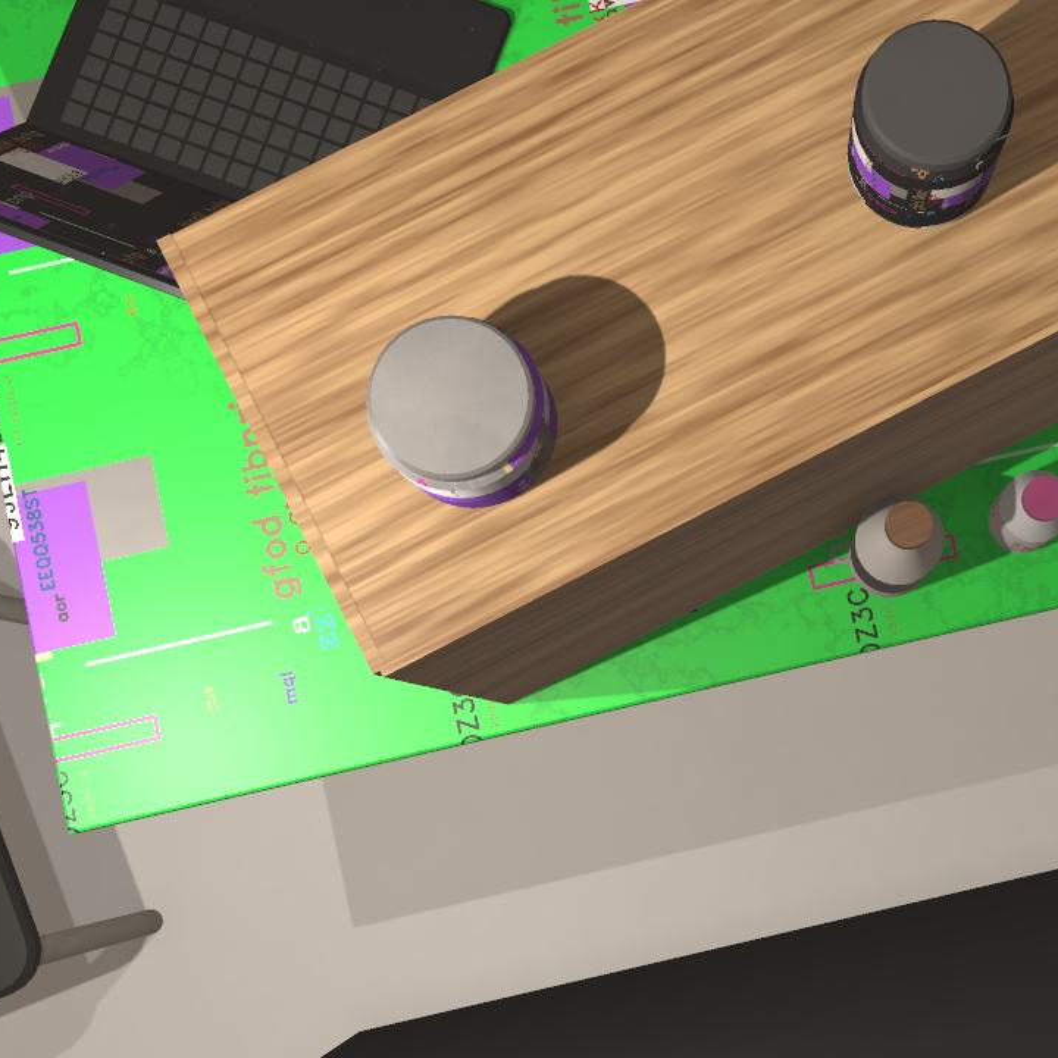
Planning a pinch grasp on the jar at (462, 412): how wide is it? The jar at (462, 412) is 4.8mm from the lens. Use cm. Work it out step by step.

4.8mm can't be right, so I'll go by the picture.
Depth ~ 102.9 cm
Endpoints: (391, 339), (533, 481)
Apparent size = sqrt((533 - 391)**2 + (481 - 339)**2) = 201 px
Focal length ~ 2210 px
True size = depth * apparent size / focal length = 102.9 * 201 / 2210 = 9.4 cm
